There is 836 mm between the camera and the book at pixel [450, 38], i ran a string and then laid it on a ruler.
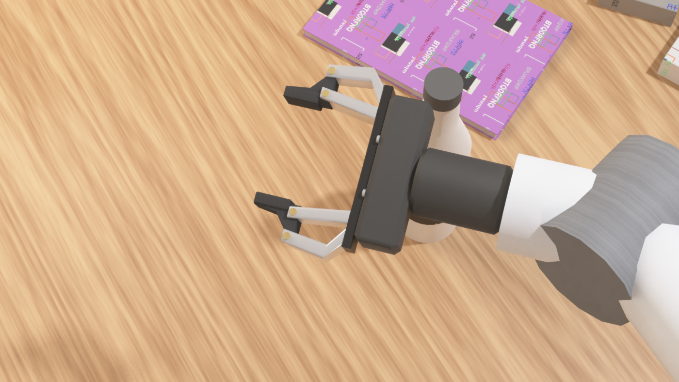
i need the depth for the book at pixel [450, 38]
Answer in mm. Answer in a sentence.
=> The camera is 836 mm from the book at pixel [450, 38].
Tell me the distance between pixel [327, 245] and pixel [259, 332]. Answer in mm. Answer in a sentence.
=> I get 266 mm.
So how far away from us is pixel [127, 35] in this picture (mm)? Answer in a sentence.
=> It's 852 mm away.
